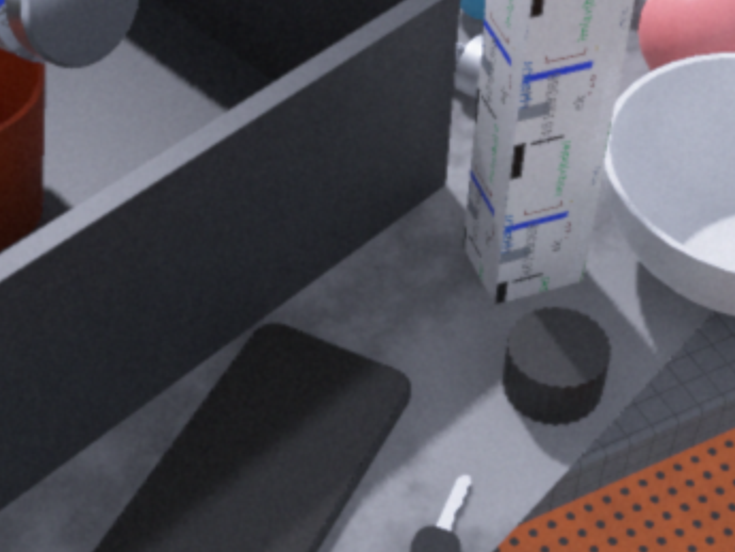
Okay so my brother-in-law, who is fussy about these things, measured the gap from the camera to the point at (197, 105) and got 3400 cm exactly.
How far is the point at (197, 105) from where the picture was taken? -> About 77.3 cm, going by the photo. Is 3400 cm a typo?
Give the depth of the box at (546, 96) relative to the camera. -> 60.1 cm
